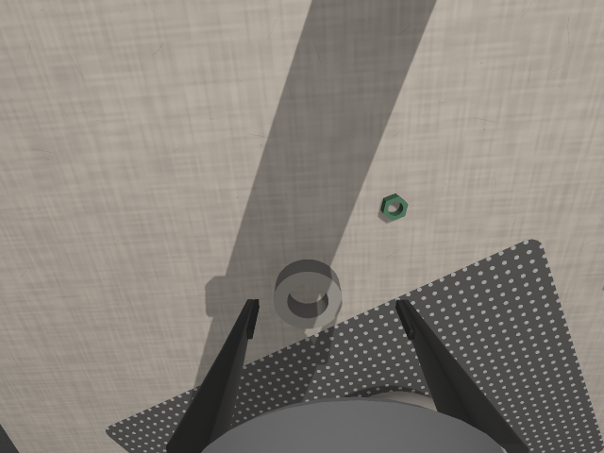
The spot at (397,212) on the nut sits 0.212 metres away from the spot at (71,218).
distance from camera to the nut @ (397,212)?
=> The depth is 0.192 metres.
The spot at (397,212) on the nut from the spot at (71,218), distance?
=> I'll go with the given 0.212 metres.
